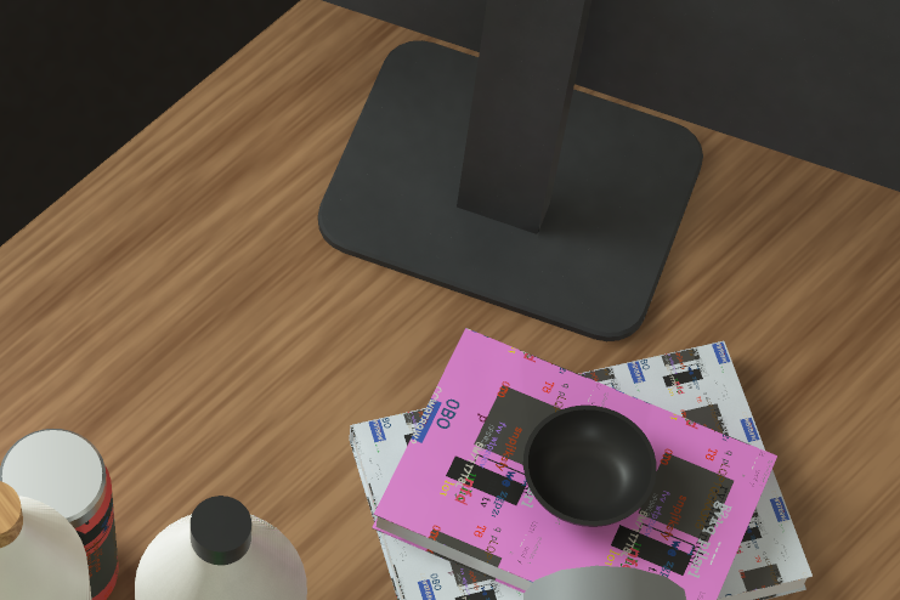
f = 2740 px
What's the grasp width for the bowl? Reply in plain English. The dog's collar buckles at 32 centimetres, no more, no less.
My estimate is 8 centimetres.
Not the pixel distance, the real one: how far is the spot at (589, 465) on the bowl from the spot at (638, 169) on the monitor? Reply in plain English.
Close to 24 centimetres.
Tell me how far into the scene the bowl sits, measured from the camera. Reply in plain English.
Maybe 164 centimetres.
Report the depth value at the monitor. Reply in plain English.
177 centimetres, roughly.
